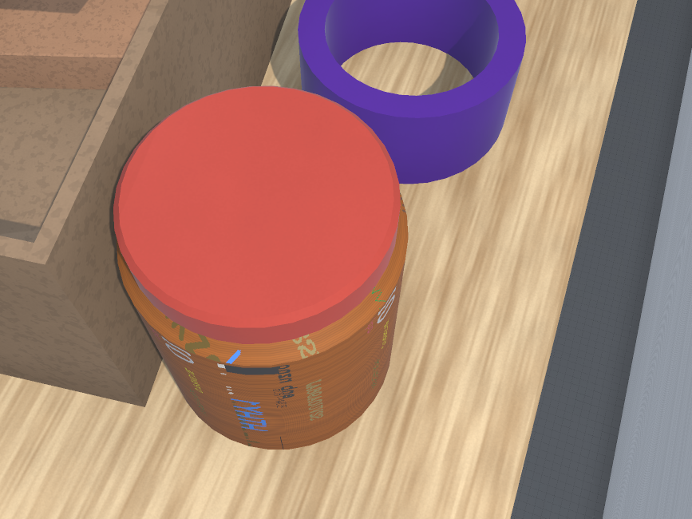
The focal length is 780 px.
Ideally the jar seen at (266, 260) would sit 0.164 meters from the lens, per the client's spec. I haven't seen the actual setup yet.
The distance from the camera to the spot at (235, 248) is 0.212 meters.
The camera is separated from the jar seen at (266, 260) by 0.211 meters.
